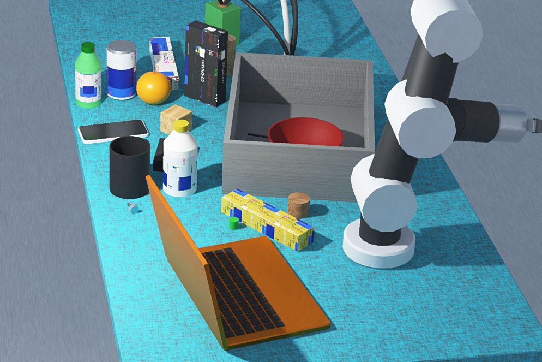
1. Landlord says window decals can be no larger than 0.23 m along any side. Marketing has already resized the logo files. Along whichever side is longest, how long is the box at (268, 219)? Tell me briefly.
The overall length of the box at (268, 219) works out to 0.21 m.
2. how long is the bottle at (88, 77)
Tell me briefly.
The longest visible dimension of the bottle at (88, 77) is 0.15 m.
